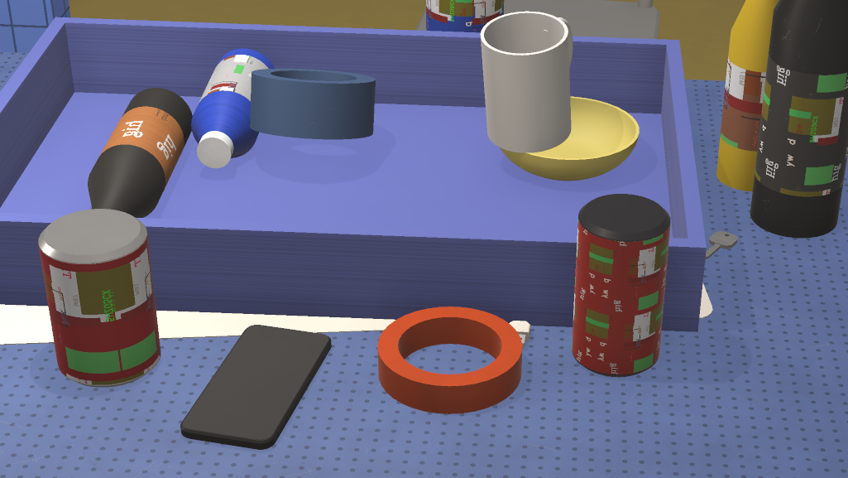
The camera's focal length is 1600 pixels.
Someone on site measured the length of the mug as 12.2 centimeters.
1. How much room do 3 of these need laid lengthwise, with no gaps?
That would be 36.6 centimeters.
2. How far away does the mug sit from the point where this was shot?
That's 134.5 centimeters.
